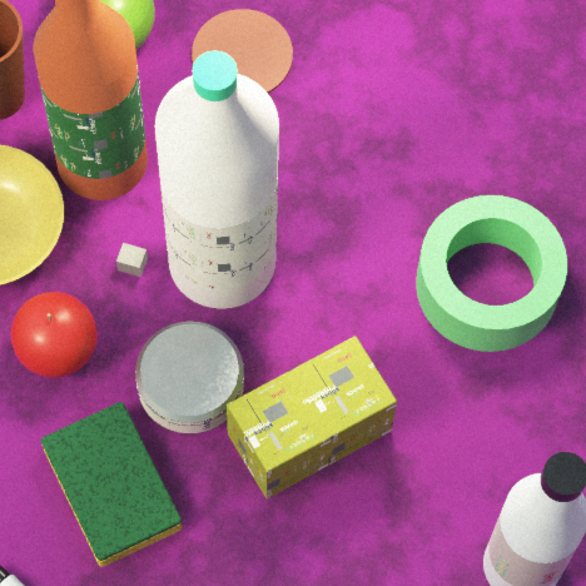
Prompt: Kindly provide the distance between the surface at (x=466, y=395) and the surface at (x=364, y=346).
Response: 0.09 meters.

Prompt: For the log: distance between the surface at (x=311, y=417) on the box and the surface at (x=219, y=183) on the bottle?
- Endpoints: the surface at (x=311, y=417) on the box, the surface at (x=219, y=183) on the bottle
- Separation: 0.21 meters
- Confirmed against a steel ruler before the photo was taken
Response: 0.21 meters.

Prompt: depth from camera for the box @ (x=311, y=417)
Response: 1.49 meters.

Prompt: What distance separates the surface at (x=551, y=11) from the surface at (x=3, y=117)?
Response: 0.48 meters.

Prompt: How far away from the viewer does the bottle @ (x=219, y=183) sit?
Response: 1.39 meters.

